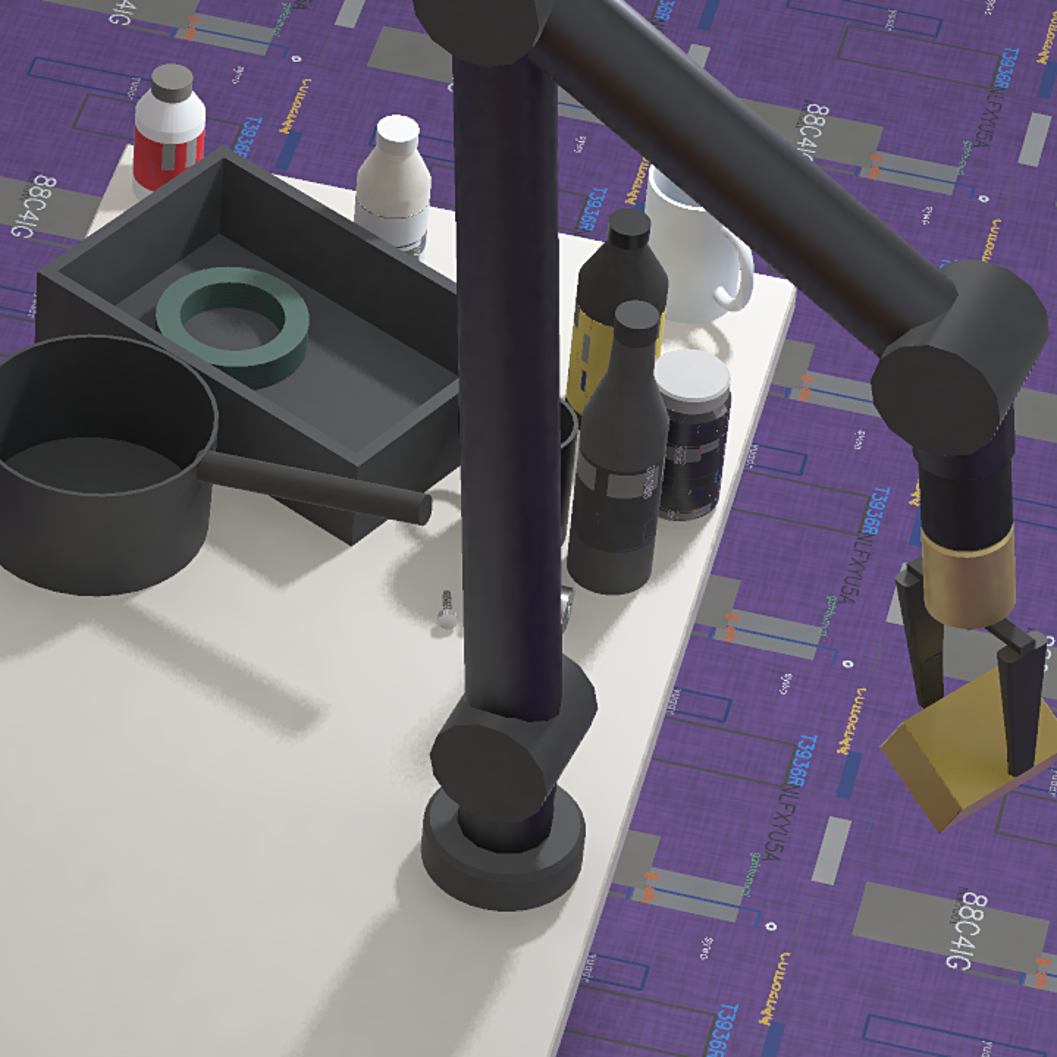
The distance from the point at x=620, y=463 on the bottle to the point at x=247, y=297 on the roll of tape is 0.4 metres.
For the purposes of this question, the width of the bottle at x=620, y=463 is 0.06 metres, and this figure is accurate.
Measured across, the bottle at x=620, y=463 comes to 0.06 metres.
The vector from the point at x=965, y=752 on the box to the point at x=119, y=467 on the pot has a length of 0.8 metres.
